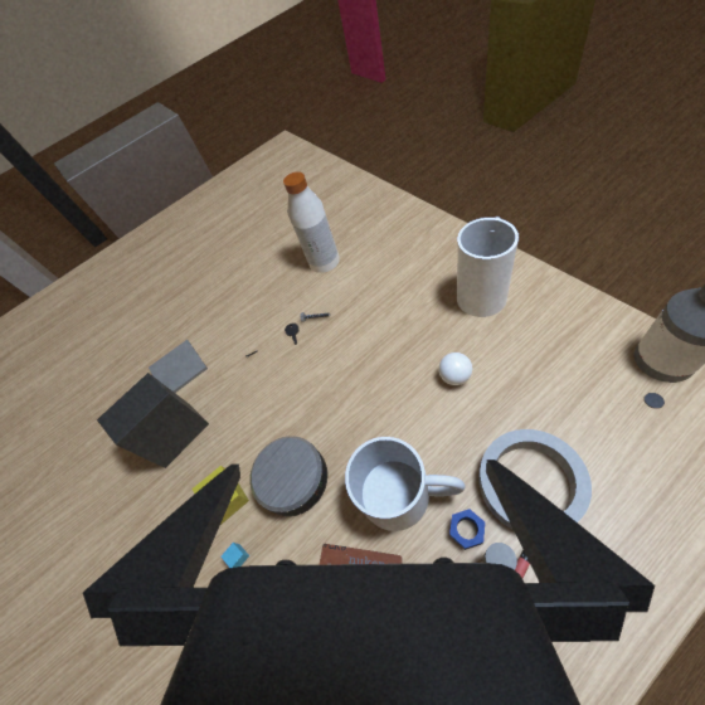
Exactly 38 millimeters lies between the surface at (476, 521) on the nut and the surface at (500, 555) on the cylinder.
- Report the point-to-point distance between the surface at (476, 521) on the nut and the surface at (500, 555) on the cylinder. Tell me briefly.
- 38 millimeters, going by the figure you gave.
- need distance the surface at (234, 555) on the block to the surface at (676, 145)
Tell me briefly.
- It comes to 1869 millimeters.
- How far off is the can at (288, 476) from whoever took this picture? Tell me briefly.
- The camera is 317 millimeters from the can at (288, 476).
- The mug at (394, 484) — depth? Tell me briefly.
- The depth is 319 millimeters.
